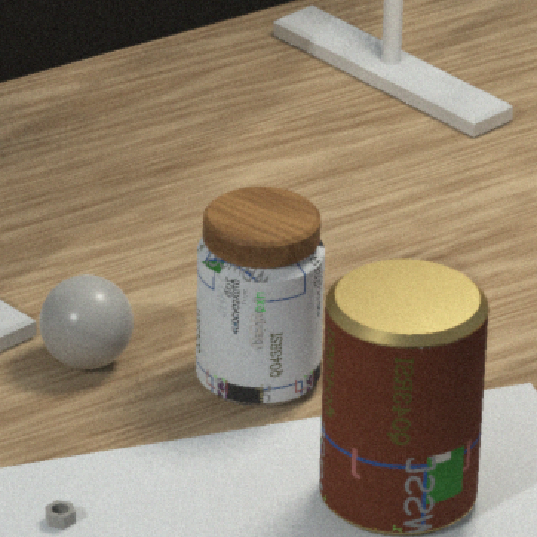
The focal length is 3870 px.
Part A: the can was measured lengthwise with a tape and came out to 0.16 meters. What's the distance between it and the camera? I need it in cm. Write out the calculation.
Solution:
Actual size ≈ 16.0 cm (from the question)
Opposite edges: (398, 536), (408, 260)
Size in pixels = sqrt((408 - 398)^2 + (536 - 260)^2) = 276 px
Depth = focal length * actual size / size in pixels = 3870 * 16.0 / 276 = 224.3 cm
